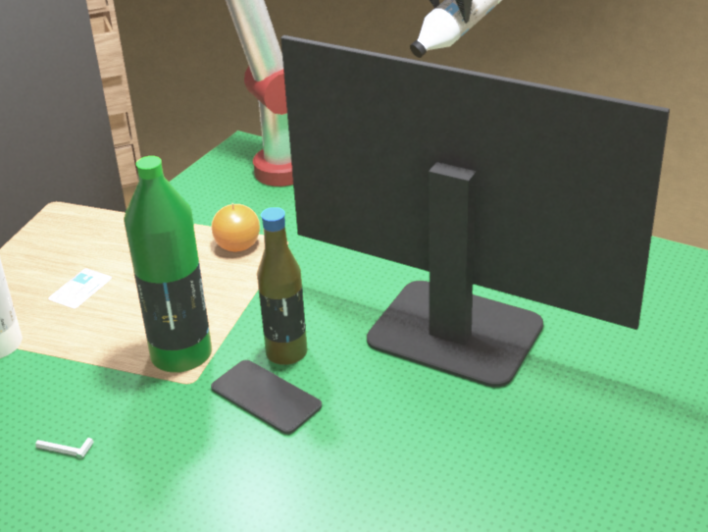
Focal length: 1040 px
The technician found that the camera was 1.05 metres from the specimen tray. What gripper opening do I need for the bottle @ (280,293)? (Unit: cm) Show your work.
Distance: about 138.4 cm
Opposite edges: (258, 288), (302, 284)
Size in the image = sqrt((302 - 258)^2 + (288 - 284)^2) = 44 px
Actual size = distance * size in the image / focal length = 138.4 * 44 / 1040 = 5.9 cm
